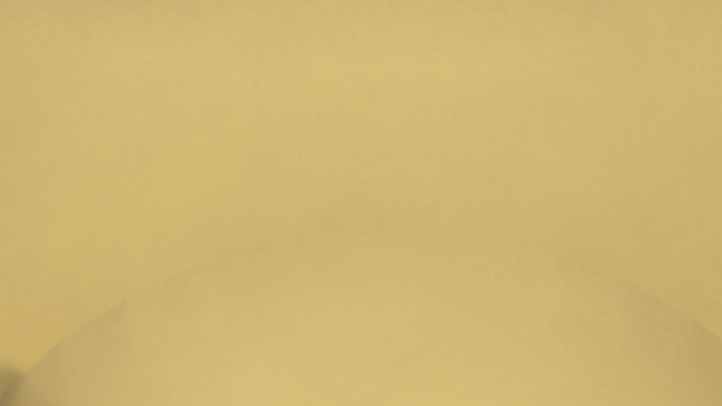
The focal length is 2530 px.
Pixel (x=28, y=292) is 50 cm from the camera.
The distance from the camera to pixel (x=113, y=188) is 50 cm.
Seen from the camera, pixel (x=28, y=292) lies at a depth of 50 cm.
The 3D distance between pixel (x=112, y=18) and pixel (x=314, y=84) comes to 5 cm.
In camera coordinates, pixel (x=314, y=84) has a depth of 50 cm.
